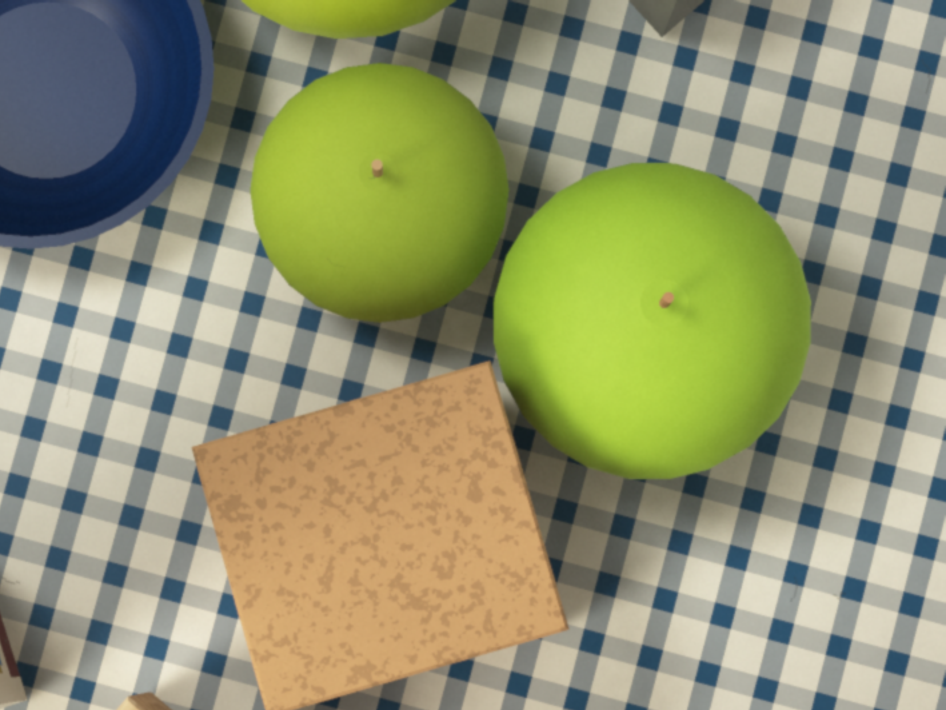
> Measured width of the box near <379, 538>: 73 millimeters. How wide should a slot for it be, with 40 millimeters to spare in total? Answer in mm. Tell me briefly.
It works out to 113 millimeters.
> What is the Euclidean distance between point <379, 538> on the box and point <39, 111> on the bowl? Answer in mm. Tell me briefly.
Straight-line distance, point <379, 538> on the box to point <39, 111> on the bowl: 159 millimeters.
